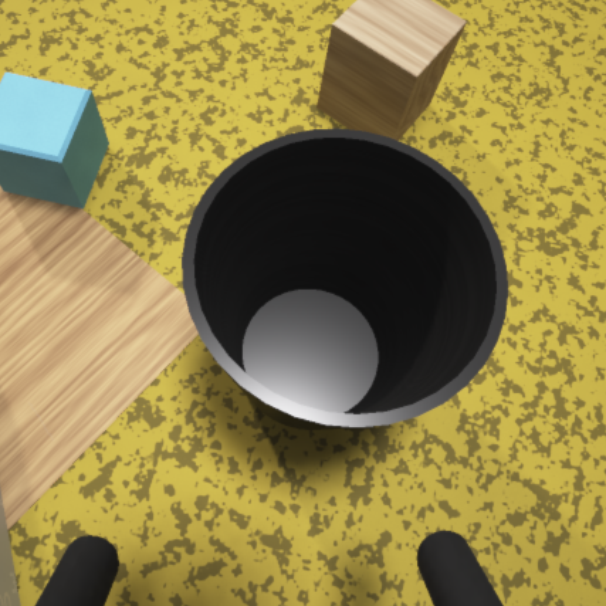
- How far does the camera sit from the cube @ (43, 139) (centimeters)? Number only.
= 20
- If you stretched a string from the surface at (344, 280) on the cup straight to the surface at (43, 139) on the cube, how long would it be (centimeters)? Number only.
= 12.2
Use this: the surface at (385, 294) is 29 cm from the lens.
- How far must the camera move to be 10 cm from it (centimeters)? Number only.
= 19
